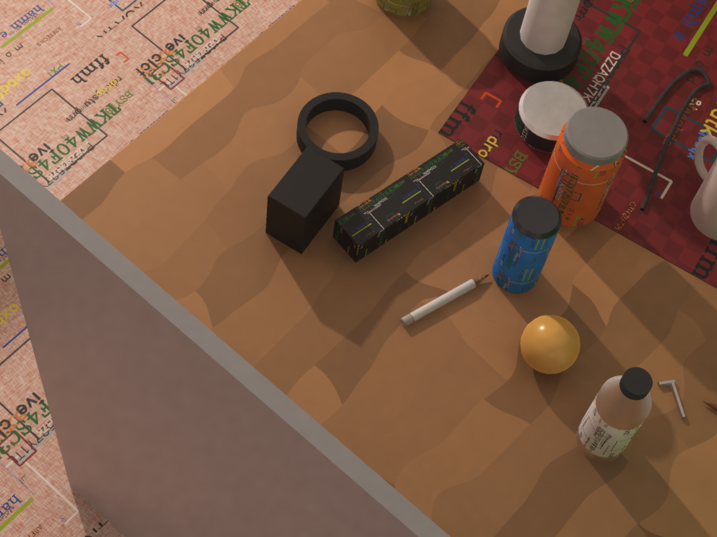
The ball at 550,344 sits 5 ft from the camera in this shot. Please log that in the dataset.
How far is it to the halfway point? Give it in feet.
2.5 ft.

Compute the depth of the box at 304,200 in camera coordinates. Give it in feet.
5.1 ft.

